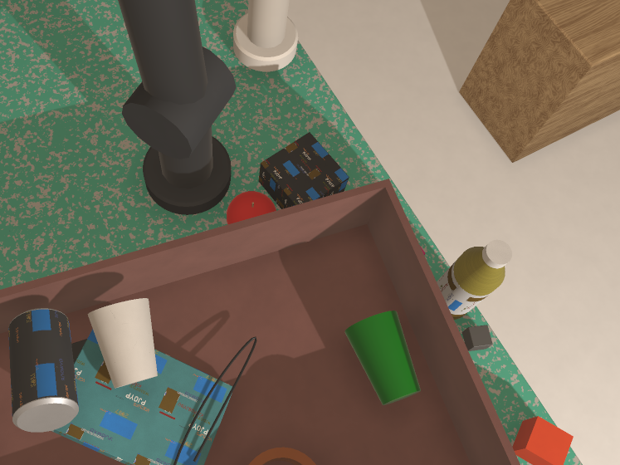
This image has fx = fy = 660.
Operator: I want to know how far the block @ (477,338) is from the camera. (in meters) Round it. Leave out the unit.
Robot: 0.87
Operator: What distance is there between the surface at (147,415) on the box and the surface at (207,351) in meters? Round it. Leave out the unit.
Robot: 0.12
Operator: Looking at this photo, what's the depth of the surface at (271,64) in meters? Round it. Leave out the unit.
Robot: 1.01
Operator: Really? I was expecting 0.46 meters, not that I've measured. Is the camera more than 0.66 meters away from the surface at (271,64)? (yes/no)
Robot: yes
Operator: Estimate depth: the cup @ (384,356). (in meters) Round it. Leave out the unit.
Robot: 0.8
